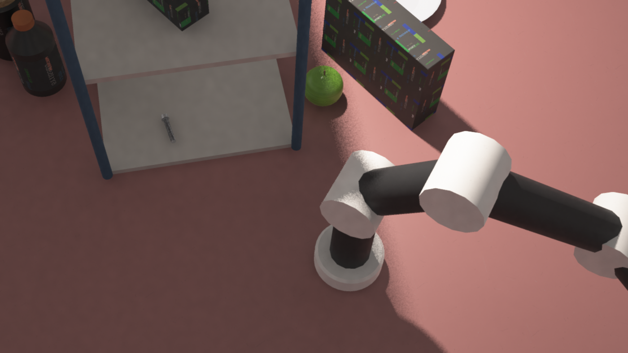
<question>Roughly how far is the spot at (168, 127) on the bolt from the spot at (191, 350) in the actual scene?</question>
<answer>About 352 millimetres</answer>
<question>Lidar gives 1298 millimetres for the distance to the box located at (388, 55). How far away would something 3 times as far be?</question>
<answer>3894 millimetres</answer>
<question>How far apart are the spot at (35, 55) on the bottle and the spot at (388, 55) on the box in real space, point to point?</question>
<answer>About 536 millimetres</answer>
